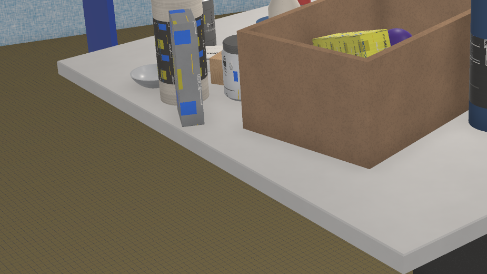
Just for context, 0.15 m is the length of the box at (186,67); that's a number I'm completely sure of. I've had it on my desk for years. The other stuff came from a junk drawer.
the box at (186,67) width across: 0.03 m
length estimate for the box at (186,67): 0.15 m
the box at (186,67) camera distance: 1.27 m
